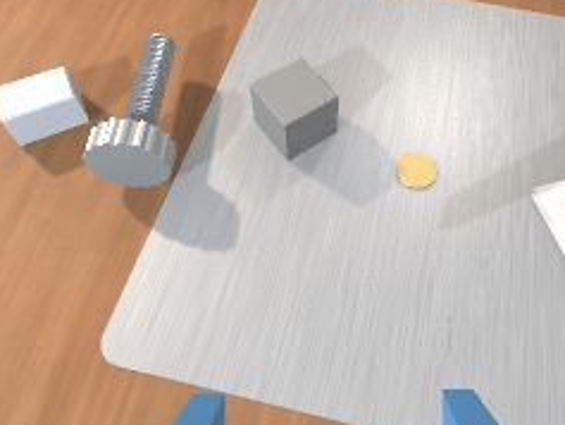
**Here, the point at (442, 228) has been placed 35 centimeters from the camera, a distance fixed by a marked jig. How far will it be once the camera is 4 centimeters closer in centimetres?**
31 centimeters

